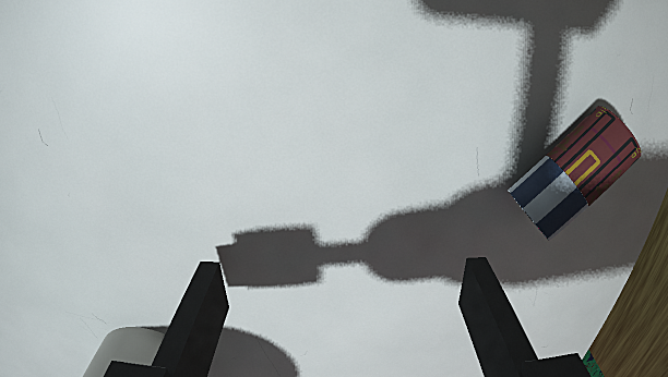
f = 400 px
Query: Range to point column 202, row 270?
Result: Approximately 14 centimeters.
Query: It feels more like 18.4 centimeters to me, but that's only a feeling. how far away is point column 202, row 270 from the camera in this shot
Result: About 14 centimeters from the camera.
